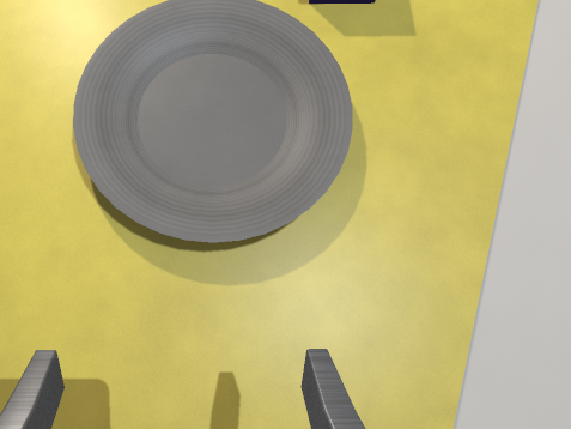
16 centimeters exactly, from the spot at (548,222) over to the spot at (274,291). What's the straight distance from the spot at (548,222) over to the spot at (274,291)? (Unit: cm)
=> Going straight from the spot at (548,222) to the spot at (274,291) covers 16 centimeters.
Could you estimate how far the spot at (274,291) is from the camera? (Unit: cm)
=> Measured from the camera, the spot at (274,291) is 24 centimeters away.
